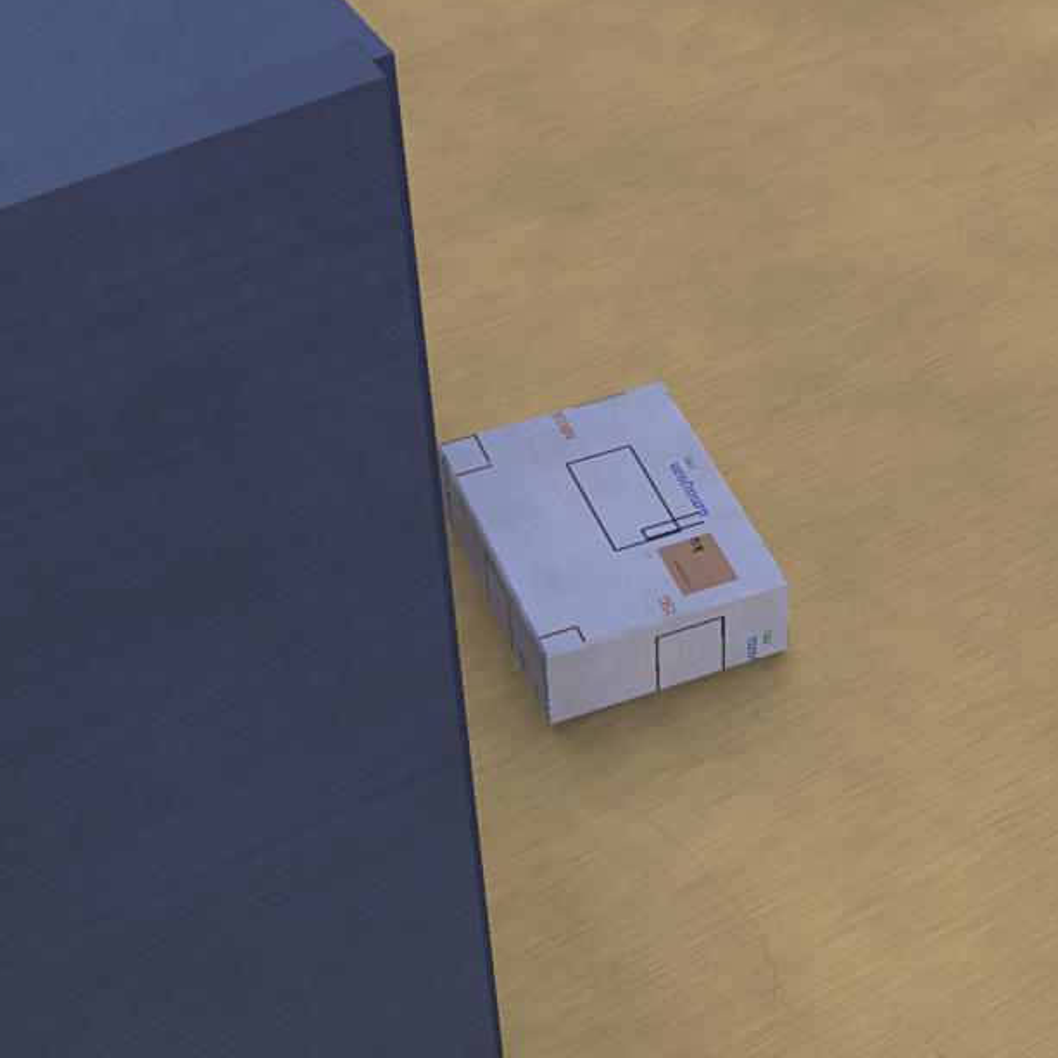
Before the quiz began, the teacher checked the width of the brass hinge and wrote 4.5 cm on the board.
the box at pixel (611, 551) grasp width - 6 cm
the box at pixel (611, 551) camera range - 53.4 cm
